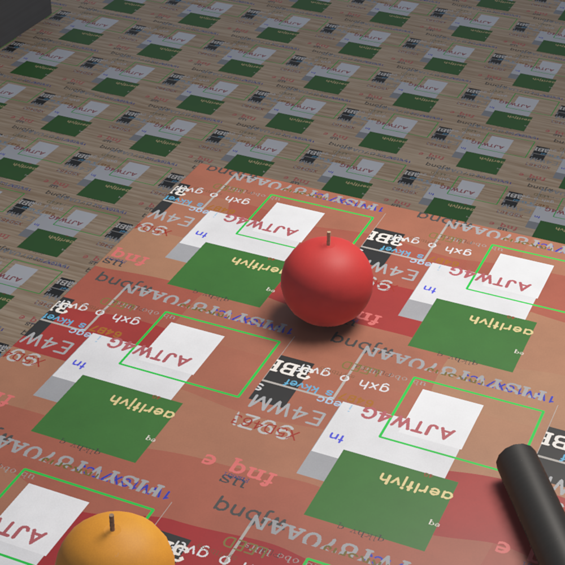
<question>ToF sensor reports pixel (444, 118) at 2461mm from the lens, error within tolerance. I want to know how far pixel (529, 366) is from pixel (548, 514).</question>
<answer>I get 162mm.</answer>
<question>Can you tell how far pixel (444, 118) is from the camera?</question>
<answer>2461mm, going by the figure you gave.</answer>
